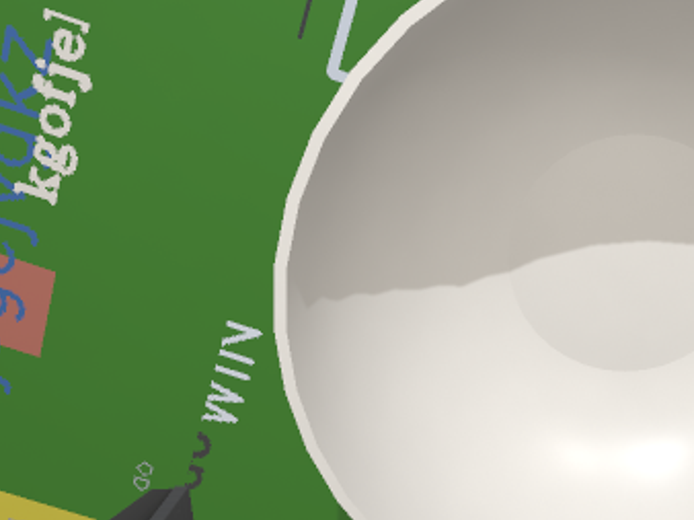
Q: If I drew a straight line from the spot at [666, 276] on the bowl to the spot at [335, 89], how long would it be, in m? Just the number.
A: 0.116
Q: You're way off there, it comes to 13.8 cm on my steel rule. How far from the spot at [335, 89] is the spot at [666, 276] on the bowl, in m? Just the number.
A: 0.138
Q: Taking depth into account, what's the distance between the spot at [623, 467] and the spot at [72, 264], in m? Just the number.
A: 0.224
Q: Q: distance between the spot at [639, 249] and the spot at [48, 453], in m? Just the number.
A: 0.253
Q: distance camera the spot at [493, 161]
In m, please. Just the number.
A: 0.33
